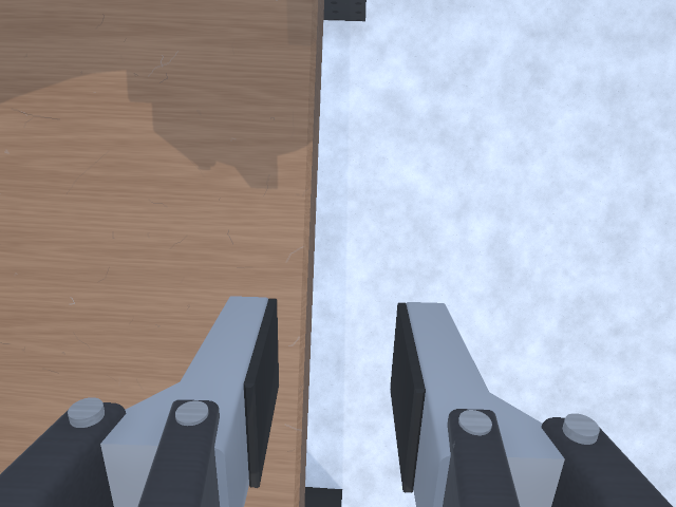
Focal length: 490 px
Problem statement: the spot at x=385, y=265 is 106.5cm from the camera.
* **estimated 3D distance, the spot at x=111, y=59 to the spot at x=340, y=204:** 86.9cm
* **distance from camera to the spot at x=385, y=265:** 106.5cm
